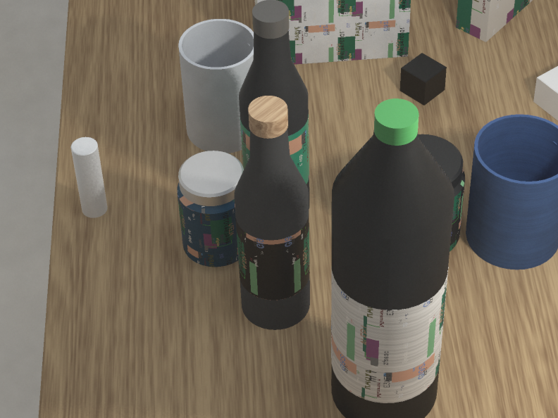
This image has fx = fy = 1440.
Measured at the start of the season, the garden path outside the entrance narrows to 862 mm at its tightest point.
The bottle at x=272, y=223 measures 58 mm across.
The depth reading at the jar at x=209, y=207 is 1230 mm.
